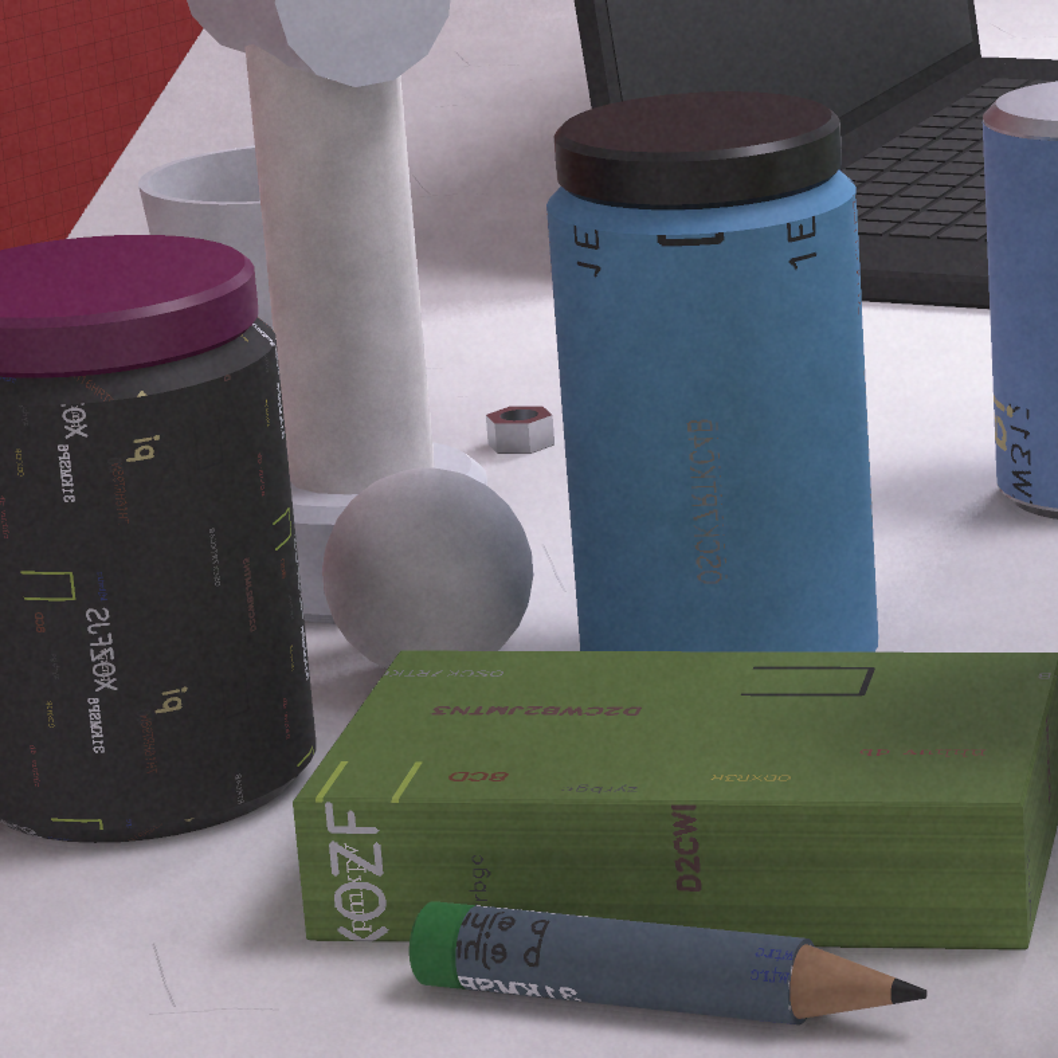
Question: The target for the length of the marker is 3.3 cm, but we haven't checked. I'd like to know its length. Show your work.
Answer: Distance from the camera ≈ 86.4 cm
Edge pixels: (409, 942), (926, 994)
Span in the image = √((926 - 409)² + (994 - 942)²) = 520 px
Focal length ≈ 3950 px
Real span = distance from the camera × span in the image / focal length = 86.4 × 520 / 3950 = 11.4 cm
